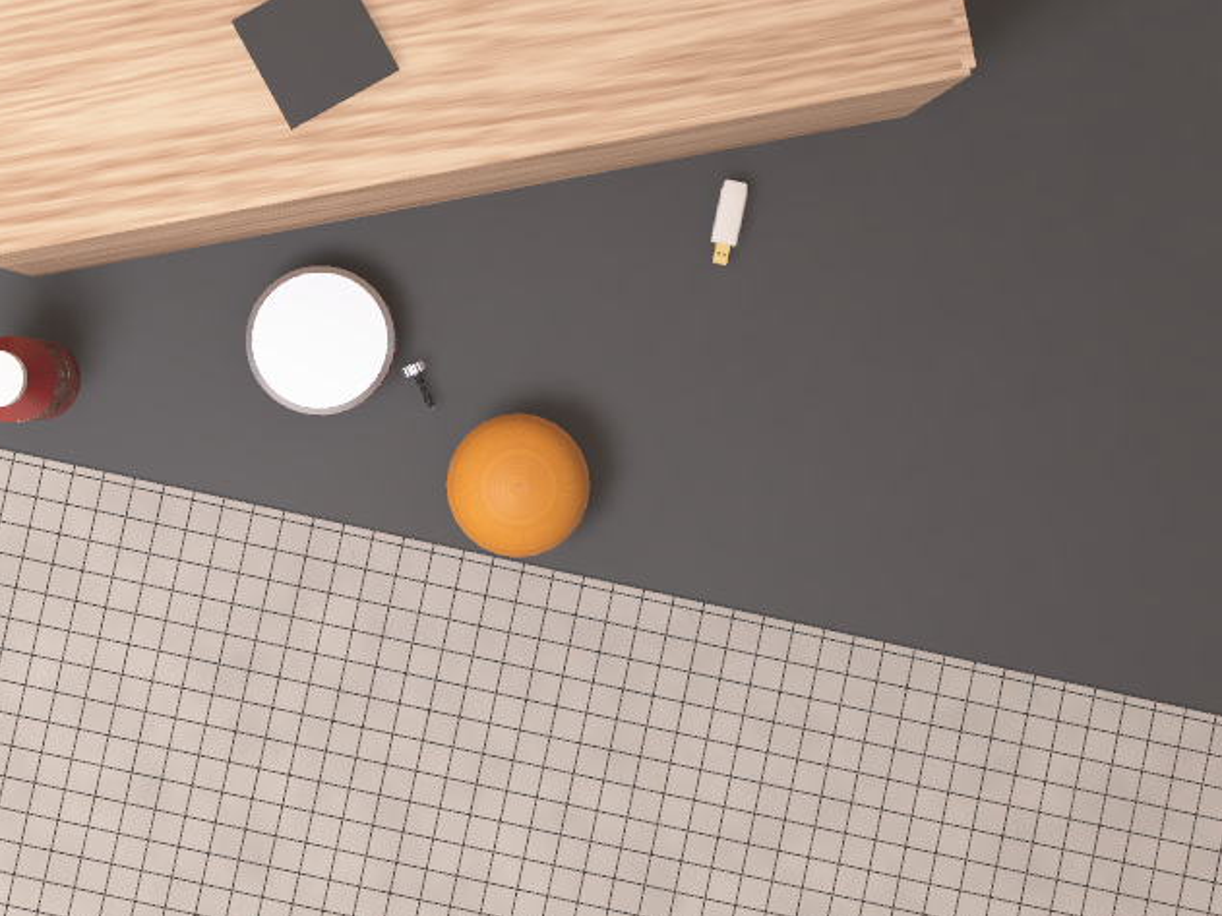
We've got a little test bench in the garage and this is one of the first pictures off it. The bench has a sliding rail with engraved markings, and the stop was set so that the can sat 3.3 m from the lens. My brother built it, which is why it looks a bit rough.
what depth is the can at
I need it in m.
3.3 m
